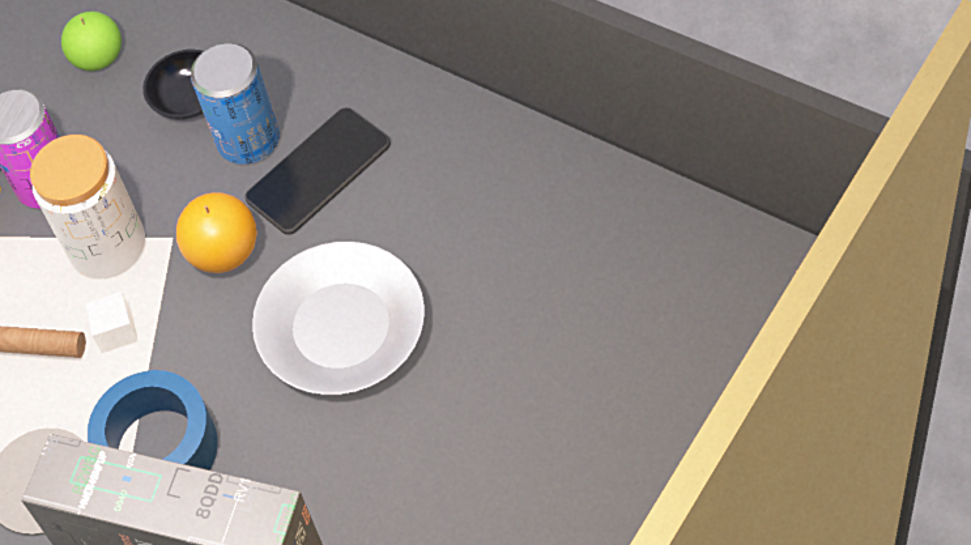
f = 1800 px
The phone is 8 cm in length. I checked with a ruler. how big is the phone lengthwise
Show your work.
Actual span: about 8.0 cm (from the question)
No estimate is needed, so the answer is 8.0 cm.
